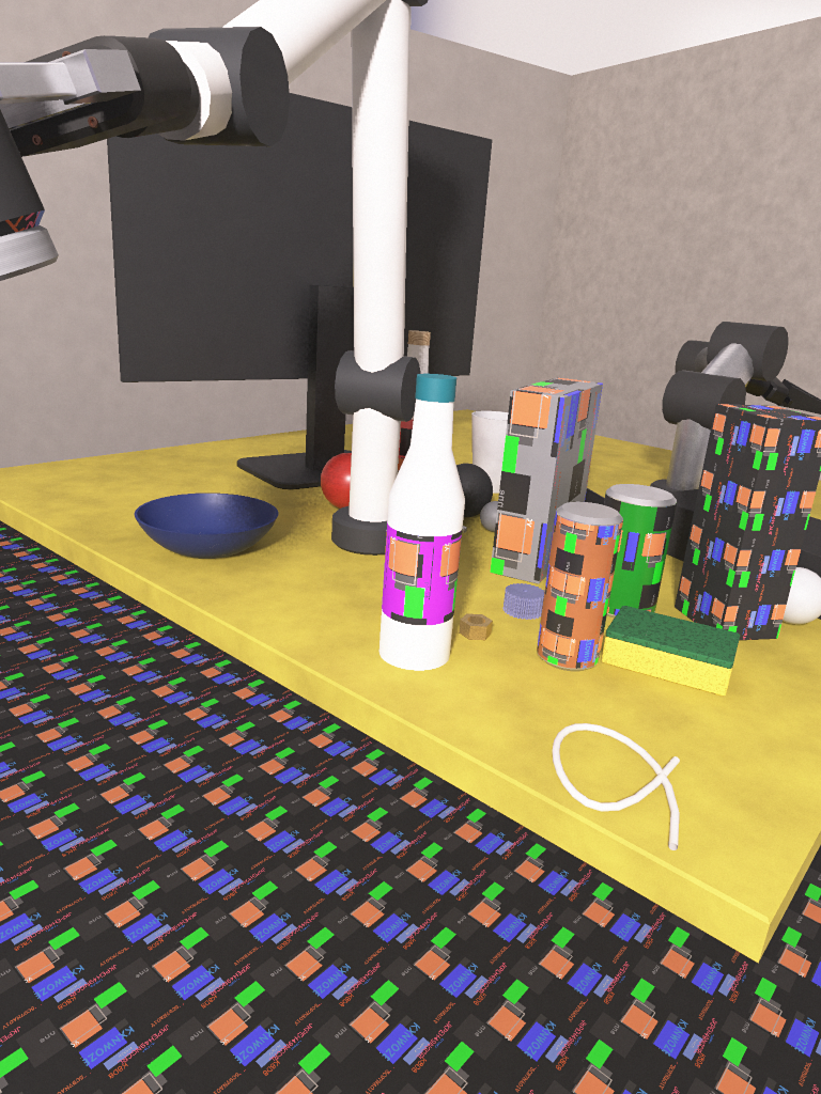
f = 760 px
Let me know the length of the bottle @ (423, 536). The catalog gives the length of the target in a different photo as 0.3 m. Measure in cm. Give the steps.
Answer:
Distance from the camera ≈ 58.0 cm
Endpoints: (411, 669), (438, 374)
Apparent size = sqrt((438 - 411)^2 + (669 - 374)^2) = 296 px
Real size = distance from the camera * apparent size / focal length = 58.0 * 296 / 760 = 22.6 cm
